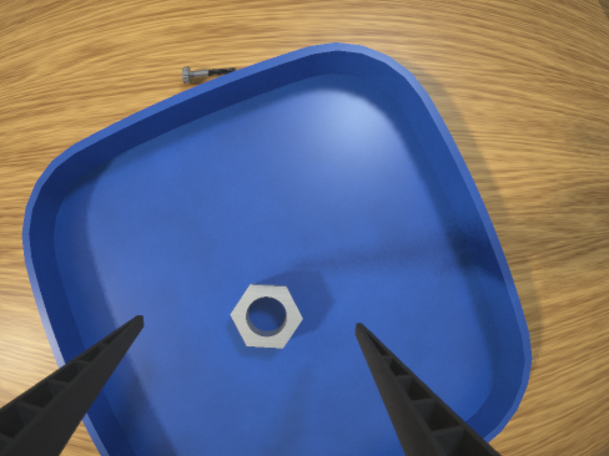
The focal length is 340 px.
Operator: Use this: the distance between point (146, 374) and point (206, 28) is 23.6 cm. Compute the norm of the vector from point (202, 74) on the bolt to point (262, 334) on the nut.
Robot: 16.2 cm.
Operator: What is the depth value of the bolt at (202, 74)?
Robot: 19.6 cm.
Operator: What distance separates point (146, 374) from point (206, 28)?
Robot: 23.6 cm.
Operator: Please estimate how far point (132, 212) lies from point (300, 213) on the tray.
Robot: 10 cm.
